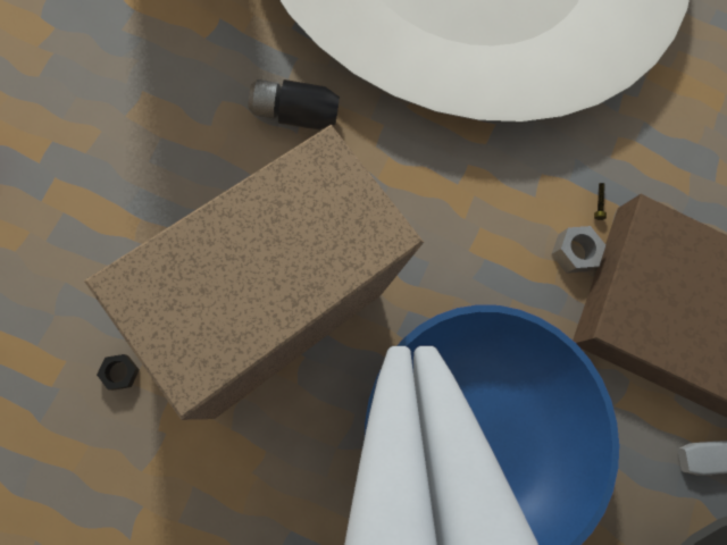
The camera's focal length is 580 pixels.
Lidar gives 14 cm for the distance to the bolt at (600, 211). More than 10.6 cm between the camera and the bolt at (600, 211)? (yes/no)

yes

